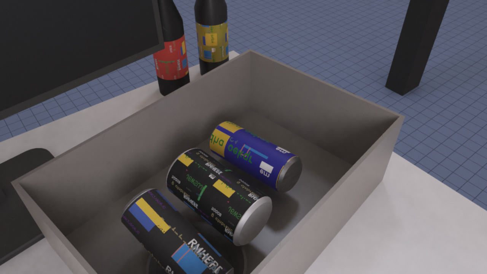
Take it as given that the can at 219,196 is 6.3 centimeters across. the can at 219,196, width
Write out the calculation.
Physical span = 6.3 cm, as given
Answer: 6.3 cm
